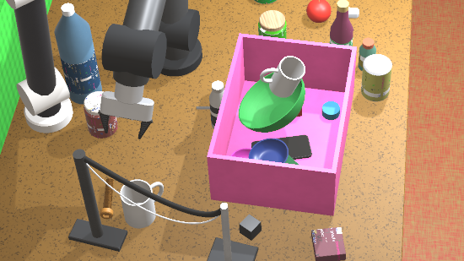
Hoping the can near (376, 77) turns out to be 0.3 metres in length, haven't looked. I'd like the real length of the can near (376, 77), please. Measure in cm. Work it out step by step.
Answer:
Depth ~ 285.2 cm
Edges: (374, 101), (378, 54)
Apparent size = sqrt((378 - 374)**2 + (101 - 54)**2) = 47 px
Focal length ~ 1110 px
Actual size = depth * apparent size / focal length = 285.2 * 47 / 1110 = 12.1 cm
